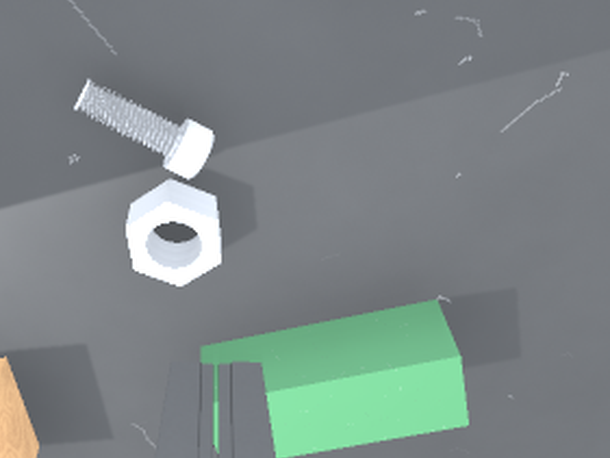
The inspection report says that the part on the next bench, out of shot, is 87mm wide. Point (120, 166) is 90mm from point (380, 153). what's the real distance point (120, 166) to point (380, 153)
90mm
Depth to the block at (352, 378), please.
256mm
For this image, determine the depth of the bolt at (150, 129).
216mm
